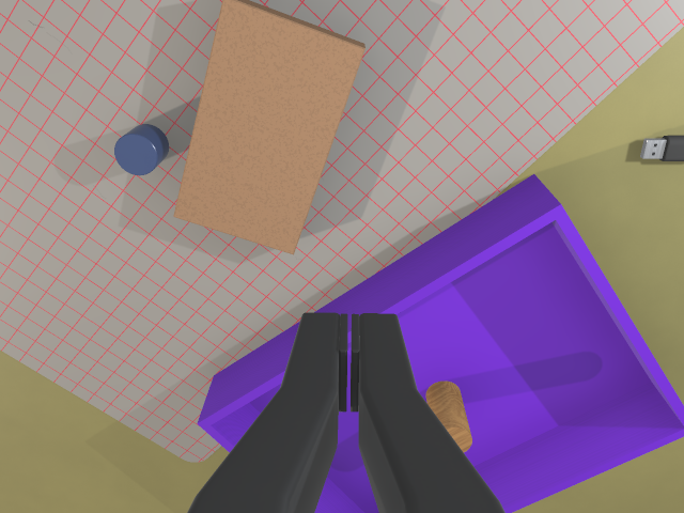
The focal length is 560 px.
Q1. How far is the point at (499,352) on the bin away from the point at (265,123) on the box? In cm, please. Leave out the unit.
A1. 24.4

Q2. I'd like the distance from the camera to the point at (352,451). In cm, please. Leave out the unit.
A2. 47.5

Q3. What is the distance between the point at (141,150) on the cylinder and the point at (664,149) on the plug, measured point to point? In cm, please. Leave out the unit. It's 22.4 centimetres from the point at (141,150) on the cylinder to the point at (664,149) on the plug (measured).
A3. 22.4

